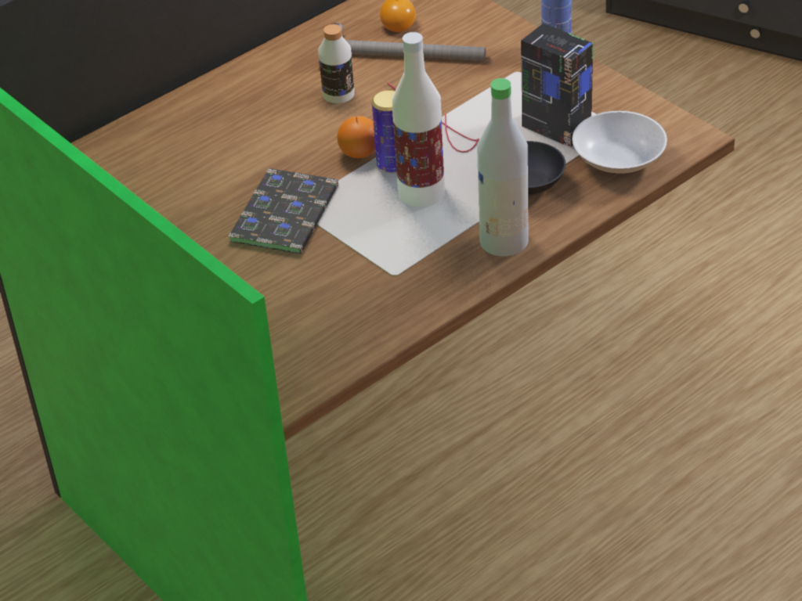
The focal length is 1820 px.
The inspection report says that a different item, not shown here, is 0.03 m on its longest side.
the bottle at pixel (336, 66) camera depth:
3.1 m
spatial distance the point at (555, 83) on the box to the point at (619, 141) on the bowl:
0.16 m
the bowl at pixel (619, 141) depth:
3.02 m
